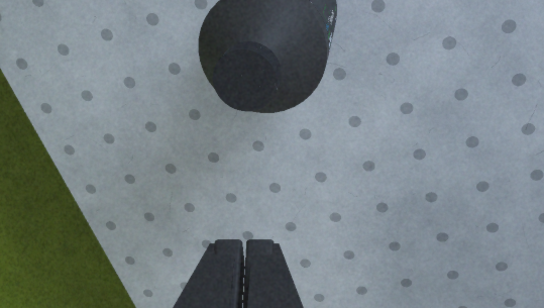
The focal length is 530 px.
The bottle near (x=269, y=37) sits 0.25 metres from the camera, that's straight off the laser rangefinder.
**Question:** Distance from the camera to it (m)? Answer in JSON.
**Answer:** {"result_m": 0.25}

